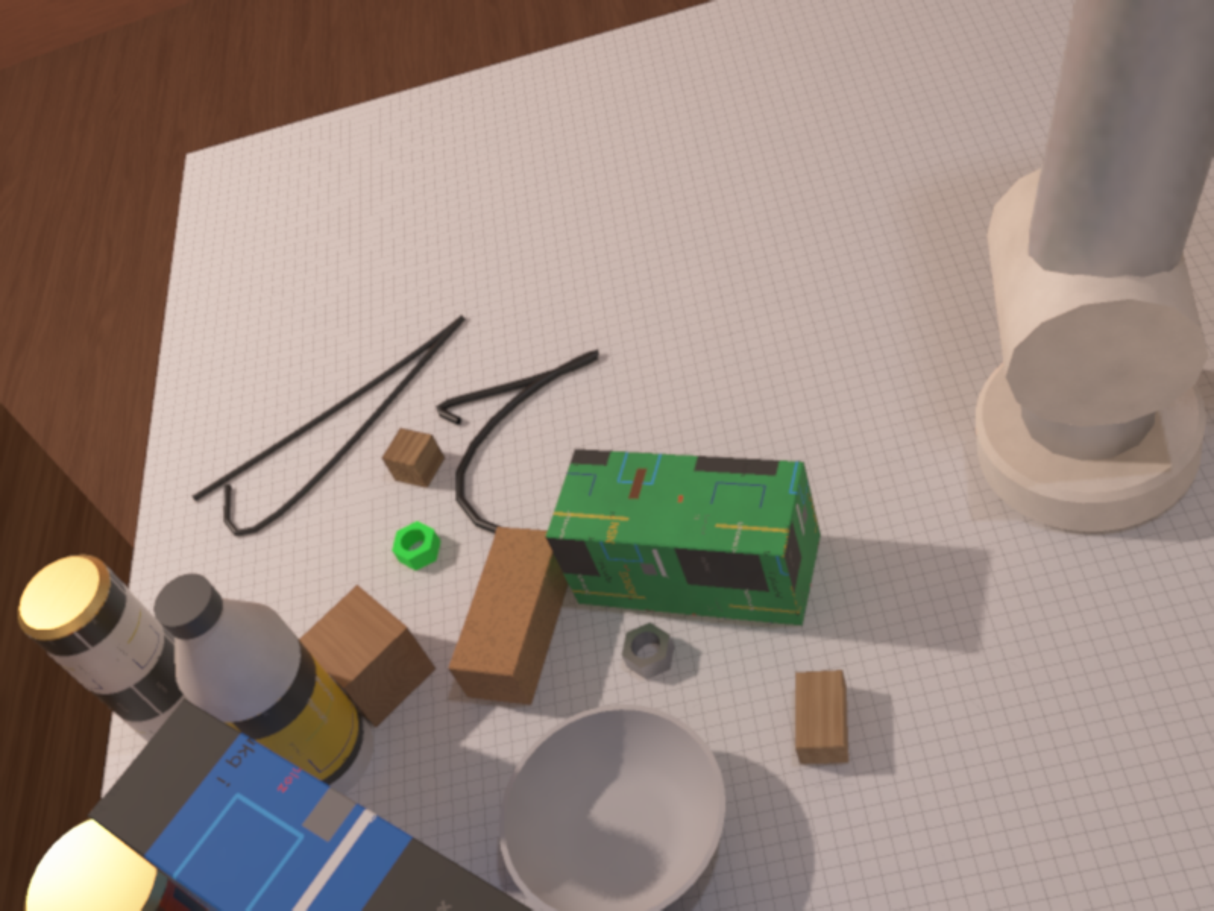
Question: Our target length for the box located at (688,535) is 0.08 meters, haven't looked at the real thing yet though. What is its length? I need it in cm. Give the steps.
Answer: Distance from the camera ≈ 77.0 cm
Endpoints: (551, 519), (819, 545)
Span in the image = sqrt((819 - 551)^2 + (545 - 519)^2) = 269 px
Focal length ≈ 1380 px
True span = distance from the camera * span in the image / focal length = 77.0 * 269 / 1380 = 15.0 cm
